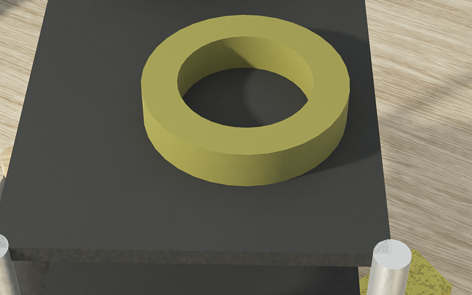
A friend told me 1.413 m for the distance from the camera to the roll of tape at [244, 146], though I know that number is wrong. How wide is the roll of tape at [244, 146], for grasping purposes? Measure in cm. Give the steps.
Distance ≈ 57.2 cm
Endpoints: (142, 100), (348, 100)
Size in the image = 348 − 142 = 206 px
Focal length ≈ 1050 px
Actual size = distance × size in the image / focal length = 57.2 × 206 / 1050 = 11.2 cm
